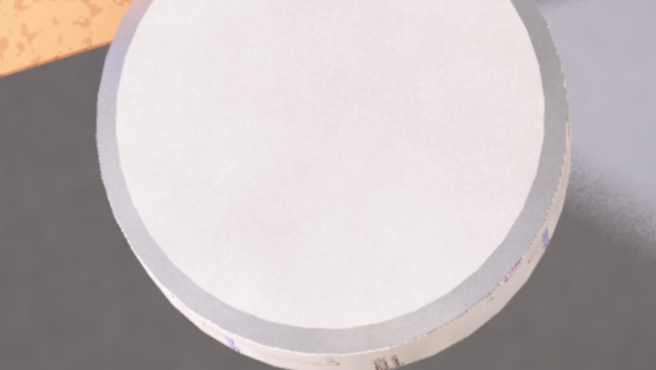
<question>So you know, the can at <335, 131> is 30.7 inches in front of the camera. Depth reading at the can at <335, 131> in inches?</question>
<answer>30.7 inches</answer>
